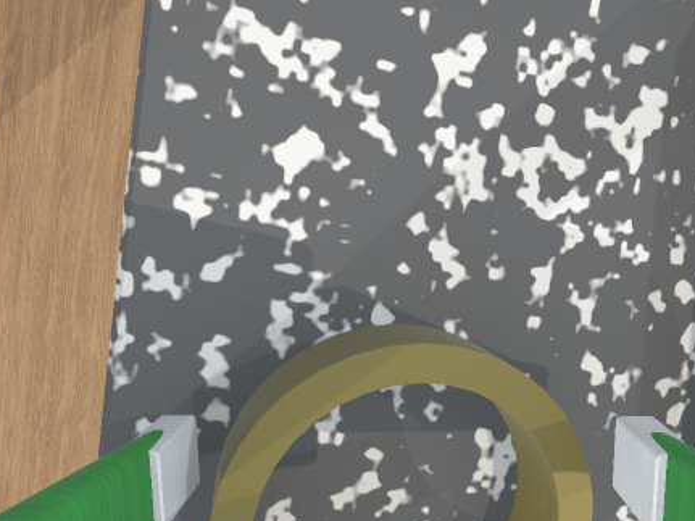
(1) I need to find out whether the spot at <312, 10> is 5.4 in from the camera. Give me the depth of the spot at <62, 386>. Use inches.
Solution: 30.7 in
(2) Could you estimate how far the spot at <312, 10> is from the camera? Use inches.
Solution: 5.8 in
